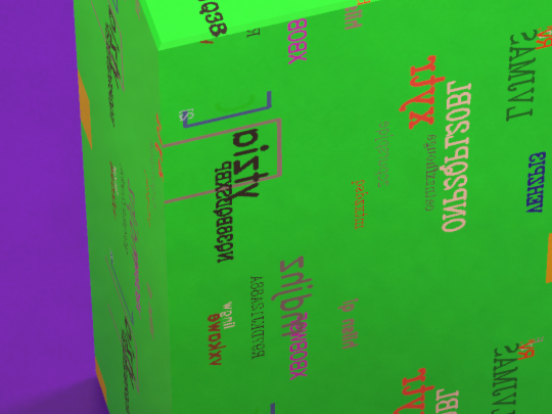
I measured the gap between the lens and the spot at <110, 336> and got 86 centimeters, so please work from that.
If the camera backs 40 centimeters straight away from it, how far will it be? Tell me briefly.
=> That would be 126 centimeters.
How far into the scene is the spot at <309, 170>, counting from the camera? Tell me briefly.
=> The camera is separated from the spot at <309, 170> by 76.4 centimeters.
